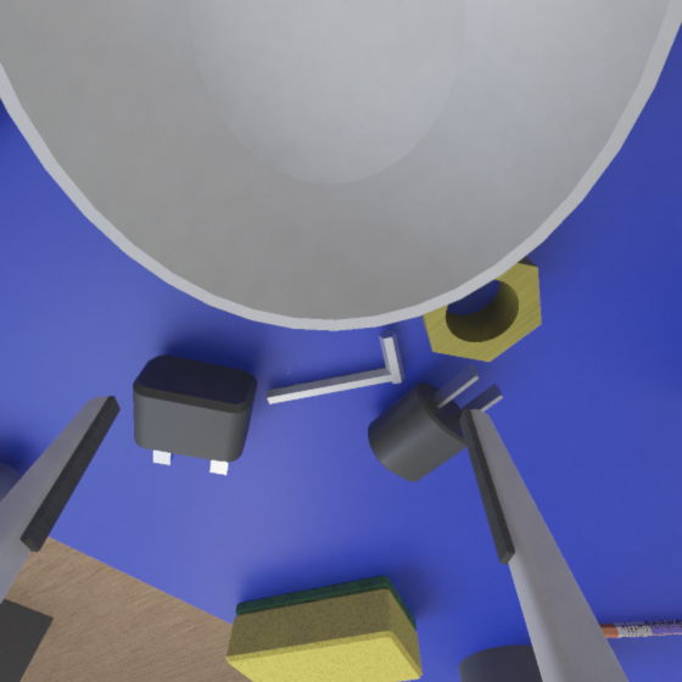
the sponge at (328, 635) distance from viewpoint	212 mm.
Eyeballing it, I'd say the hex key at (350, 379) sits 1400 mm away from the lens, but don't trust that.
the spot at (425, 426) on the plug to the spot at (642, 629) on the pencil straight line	251 mm.
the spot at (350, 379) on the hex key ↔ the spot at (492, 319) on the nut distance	53 mm.
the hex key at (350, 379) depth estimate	145 mm.
